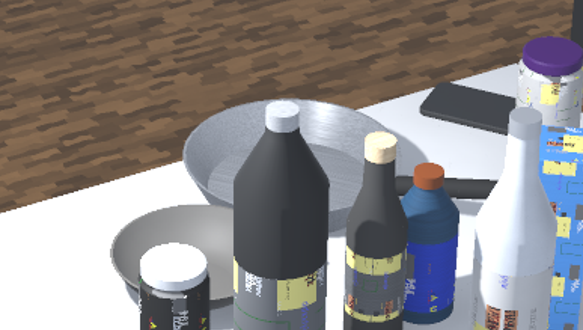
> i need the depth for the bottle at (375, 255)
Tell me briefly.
2.14 m or so.
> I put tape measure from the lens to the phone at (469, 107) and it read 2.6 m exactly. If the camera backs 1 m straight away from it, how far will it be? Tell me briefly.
That would be 3.6 m.
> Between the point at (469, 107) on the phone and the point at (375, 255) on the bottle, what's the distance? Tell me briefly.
It comes to 0.5 m.
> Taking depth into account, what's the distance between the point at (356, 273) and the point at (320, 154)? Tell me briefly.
It comes to 0.37 m.
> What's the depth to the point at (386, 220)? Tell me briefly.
Depth: 2.13 m.
